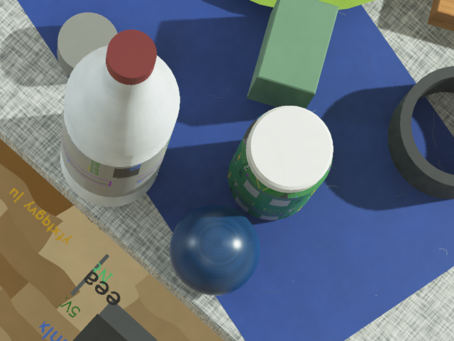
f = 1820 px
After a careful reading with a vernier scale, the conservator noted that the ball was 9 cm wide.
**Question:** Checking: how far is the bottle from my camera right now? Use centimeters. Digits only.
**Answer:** 159.1

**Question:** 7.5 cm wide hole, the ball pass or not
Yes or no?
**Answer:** No.

